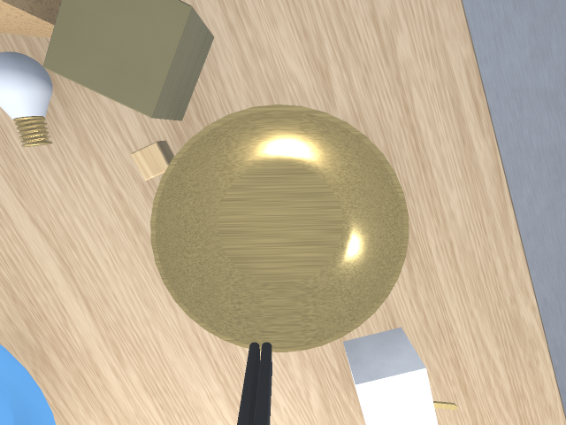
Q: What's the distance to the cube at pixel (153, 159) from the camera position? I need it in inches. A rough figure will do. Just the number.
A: 8
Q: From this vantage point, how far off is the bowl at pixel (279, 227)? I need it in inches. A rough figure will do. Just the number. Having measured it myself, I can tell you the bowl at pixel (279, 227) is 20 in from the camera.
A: 20
